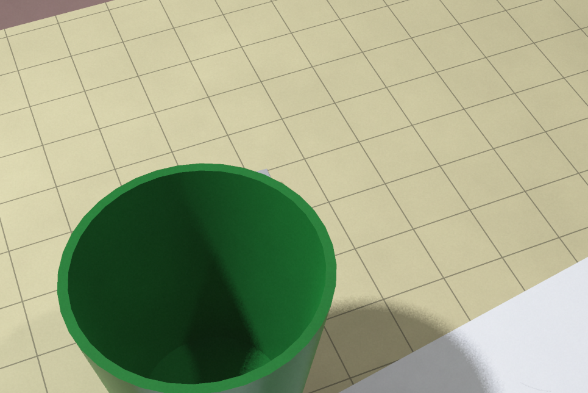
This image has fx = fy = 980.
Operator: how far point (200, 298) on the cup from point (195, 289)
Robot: 0.005 meters
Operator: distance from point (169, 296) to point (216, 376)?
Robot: 0.035 meters
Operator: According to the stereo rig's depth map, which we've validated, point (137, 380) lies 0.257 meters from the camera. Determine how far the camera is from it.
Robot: 0.257 meters
